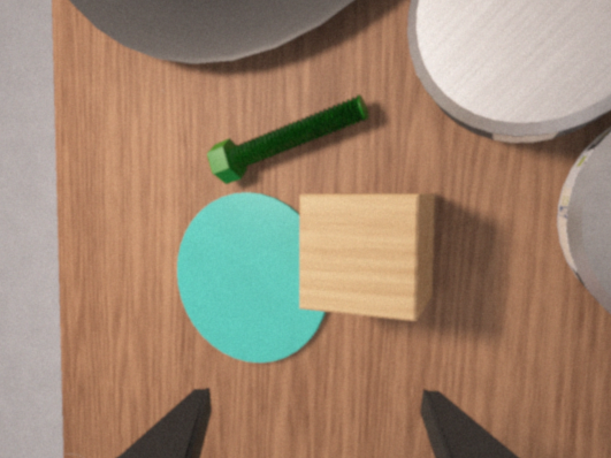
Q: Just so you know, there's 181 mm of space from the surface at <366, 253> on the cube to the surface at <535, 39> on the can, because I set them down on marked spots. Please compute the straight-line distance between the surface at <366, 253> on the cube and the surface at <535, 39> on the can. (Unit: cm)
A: 18.1 cm.
